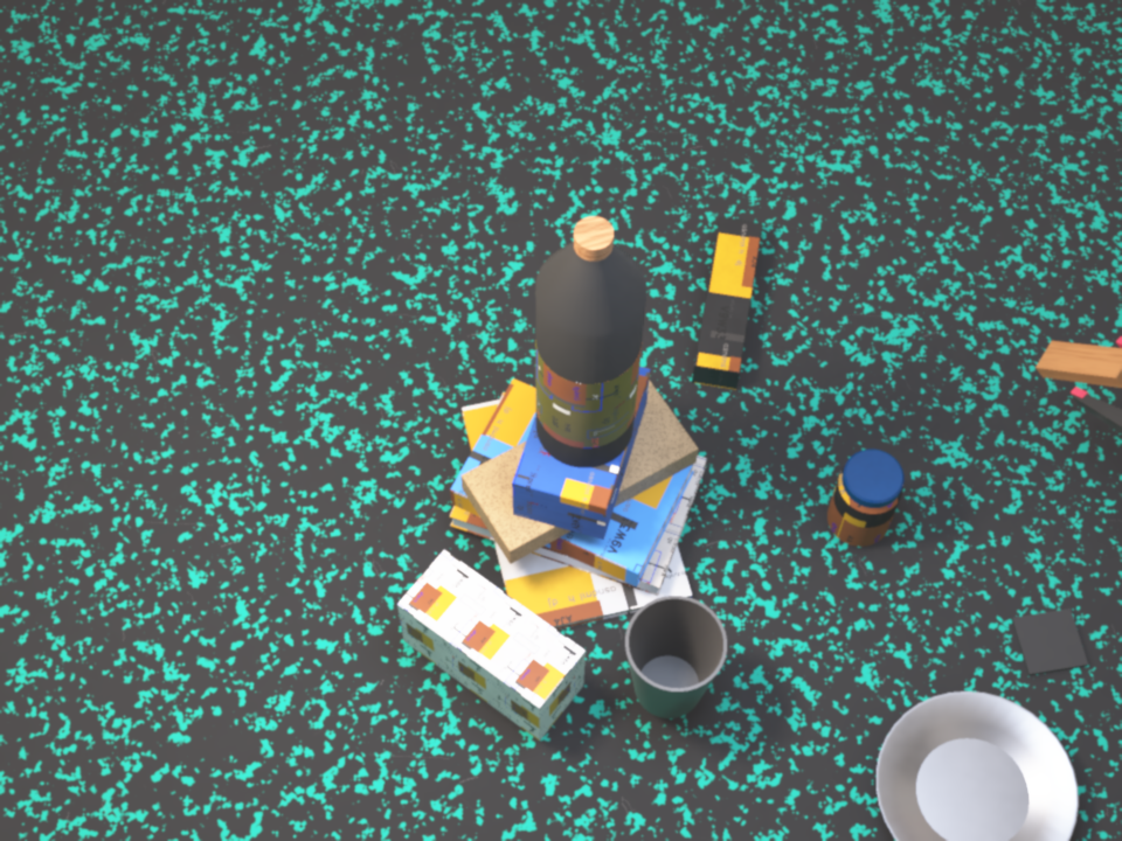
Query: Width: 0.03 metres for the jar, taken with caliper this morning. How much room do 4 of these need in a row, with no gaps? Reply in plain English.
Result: Going by the figure you gave, it's 0.12 metres.
